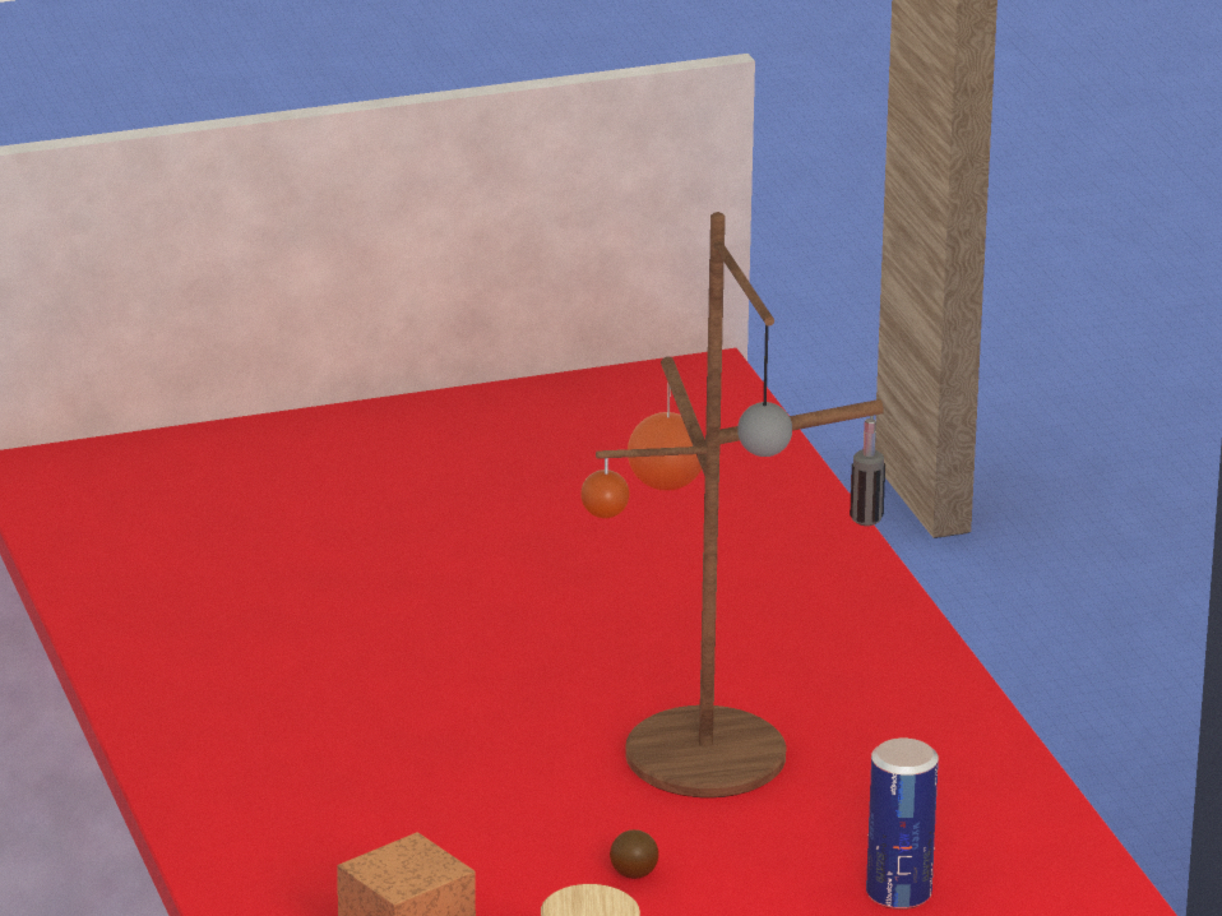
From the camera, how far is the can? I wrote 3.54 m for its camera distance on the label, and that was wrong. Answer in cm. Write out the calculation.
Real size ≈ 5.2 cm
Endpoints: (869, 822), (934, 825)
Size in pixels = √((934 - 869)² + (825 - 822)²) = 65 px
Focal length ≈ 5300 px
Depth = focal length · real size / size in pixels = 5300 · 5.2 / 65 = 424.0 cm
